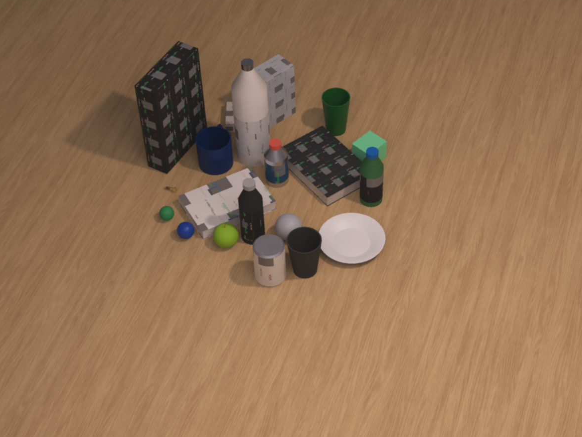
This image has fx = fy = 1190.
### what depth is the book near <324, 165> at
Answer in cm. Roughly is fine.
That's 301 cm.

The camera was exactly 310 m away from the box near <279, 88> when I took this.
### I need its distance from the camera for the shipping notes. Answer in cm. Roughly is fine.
I think there's been a mix-up: it looks like 308 cm, not 310 m.

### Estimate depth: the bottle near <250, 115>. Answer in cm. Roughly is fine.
293 cm from the camera.

